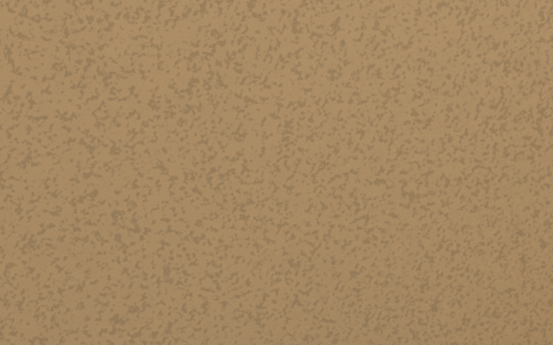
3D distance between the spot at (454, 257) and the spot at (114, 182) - 11.7 cm.
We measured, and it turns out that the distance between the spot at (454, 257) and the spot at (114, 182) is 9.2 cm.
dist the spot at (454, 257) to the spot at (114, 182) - 9.2 cm.
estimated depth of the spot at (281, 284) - 34.9 cm.
